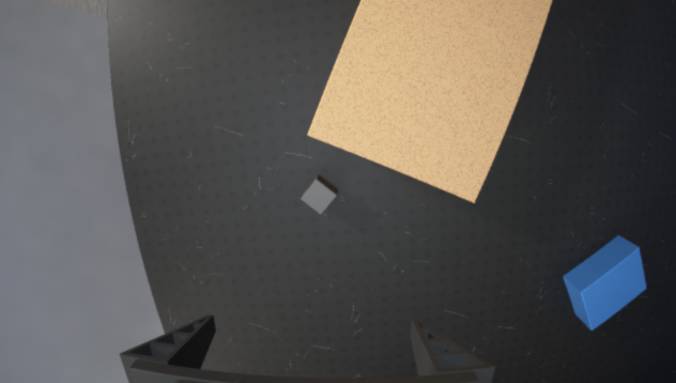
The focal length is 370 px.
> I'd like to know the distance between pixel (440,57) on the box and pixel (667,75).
12.2in
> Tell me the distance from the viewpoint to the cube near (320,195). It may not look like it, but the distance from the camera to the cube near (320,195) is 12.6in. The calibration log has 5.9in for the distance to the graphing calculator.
12.6in
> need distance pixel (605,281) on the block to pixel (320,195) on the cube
12.2in
